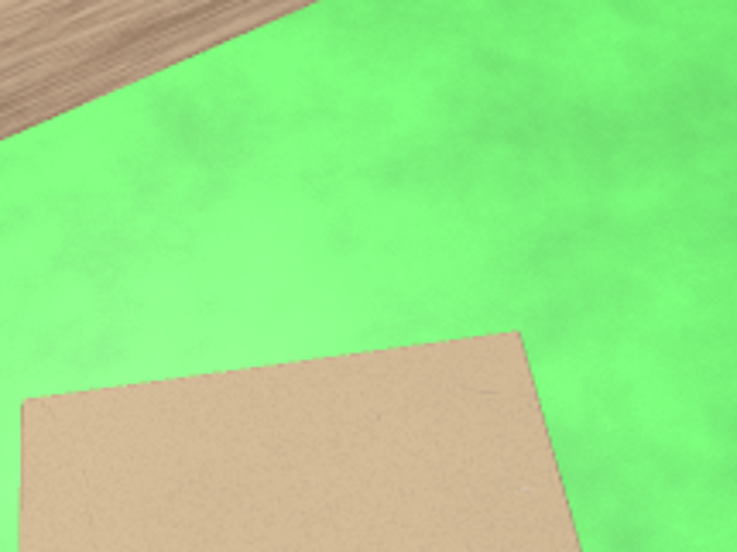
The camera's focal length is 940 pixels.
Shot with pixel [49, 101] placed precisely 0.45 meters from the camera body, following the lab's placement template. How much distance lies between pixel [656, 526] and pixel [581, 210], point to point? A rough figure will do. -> ~0.12 meters
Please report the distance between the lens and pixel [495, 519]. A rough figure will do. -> ~0.21 meters
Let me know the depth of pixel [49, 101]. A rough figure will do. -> 0.45 meters
